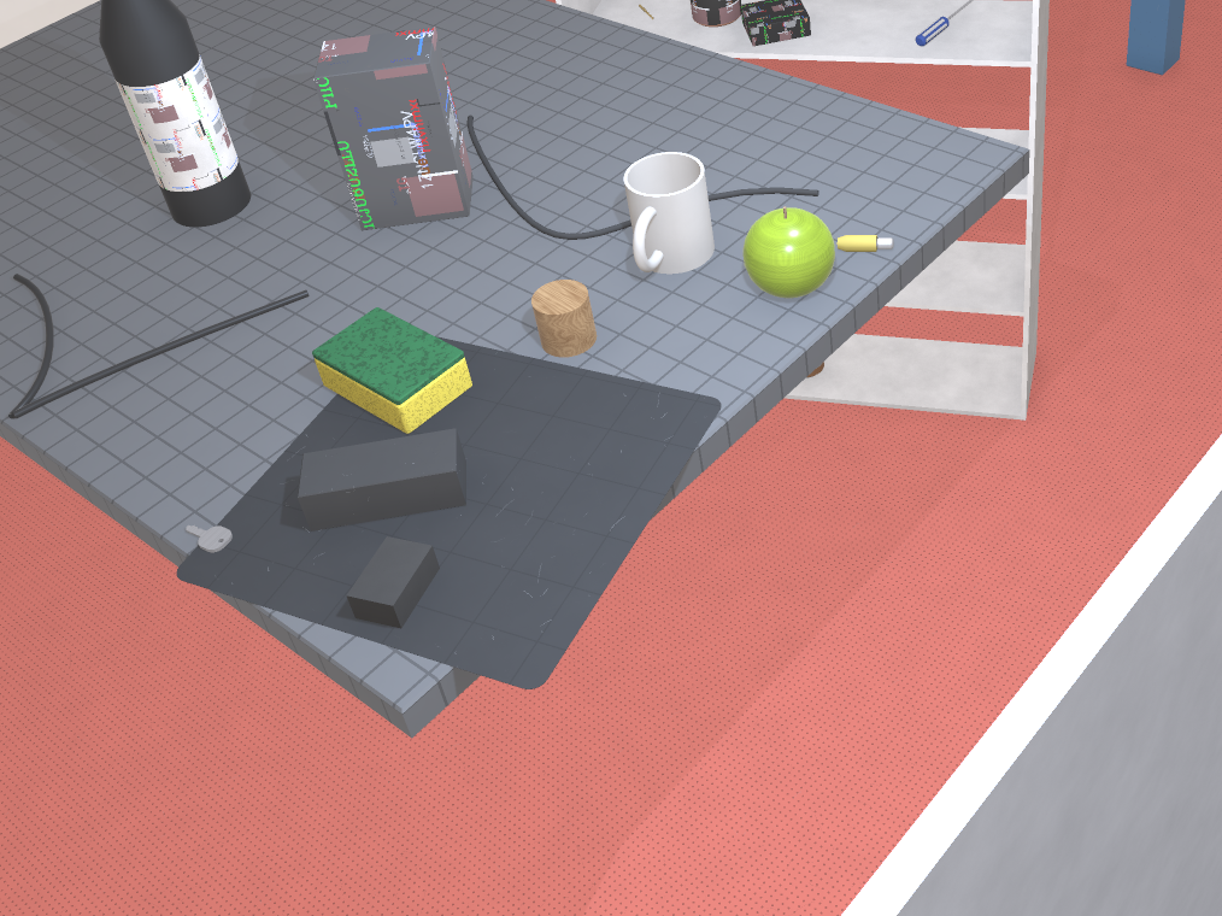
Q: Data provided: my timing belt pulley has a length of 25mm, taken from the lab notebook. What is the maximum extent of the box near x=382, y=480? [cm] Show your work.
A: Distance from the camera ~ 106.9 cm
Edge pixels: (298, 494), (466, 466)
Size in pixels = sqrt((466 - 298)**2 + (494 - 466)**2) = 170 px
Focal length ~ 1500 px
Physical size = distance from the camera * size in pixels / focal length = 106.9 * 170 / 1500 = 12.1 cm
